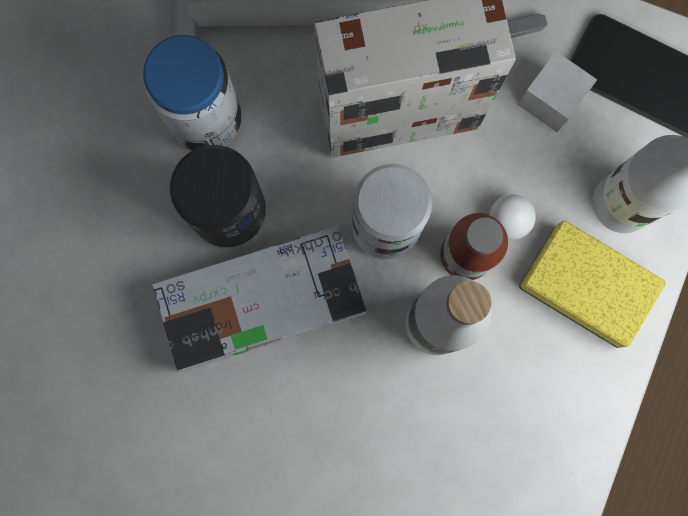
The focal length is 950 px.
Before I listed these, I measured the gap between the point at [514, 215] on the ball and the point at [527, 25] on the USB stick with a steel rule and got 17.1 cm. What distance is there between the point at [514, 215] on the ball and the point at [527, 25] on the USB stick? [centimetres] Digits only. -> 17.1
